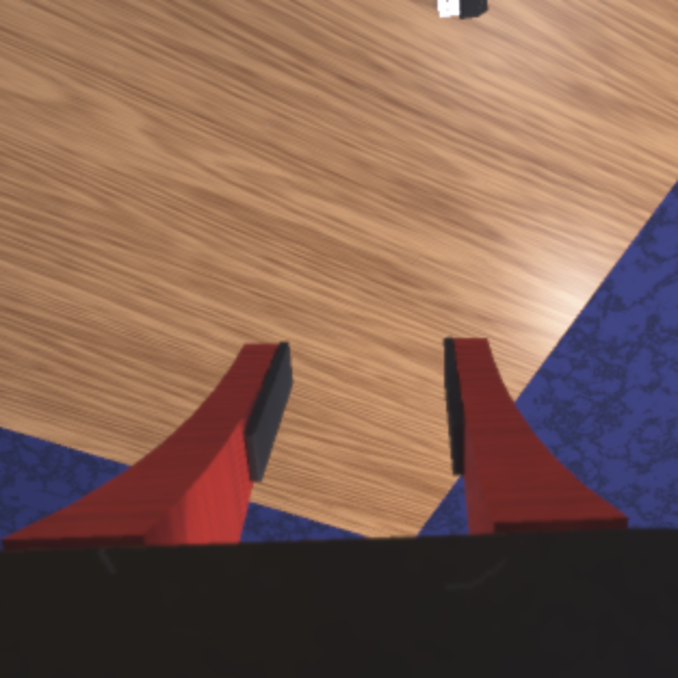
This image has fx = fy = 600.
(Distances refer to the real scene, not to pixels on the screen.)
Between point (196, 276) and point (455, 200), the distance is 0.204 metres.
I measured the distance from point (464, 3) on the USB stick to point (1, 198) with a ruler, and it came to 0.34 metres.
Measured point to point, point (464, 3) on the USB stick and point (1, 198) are 0.34 metres apart.
